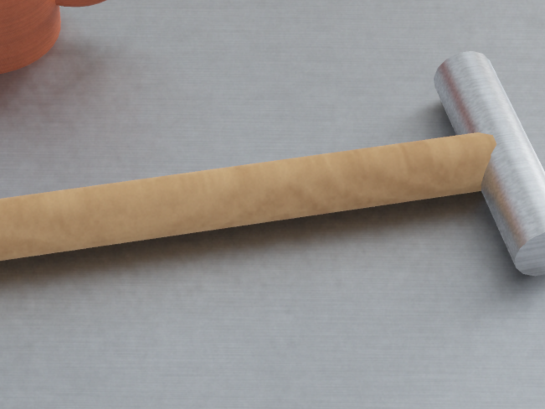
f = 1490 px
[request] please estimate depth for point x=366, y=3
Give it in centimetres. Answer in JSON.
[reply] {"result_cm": 72.3}
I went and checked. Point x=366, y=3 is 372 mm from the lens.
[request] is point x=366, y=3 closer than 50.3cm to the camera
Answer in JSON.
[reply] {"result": true}
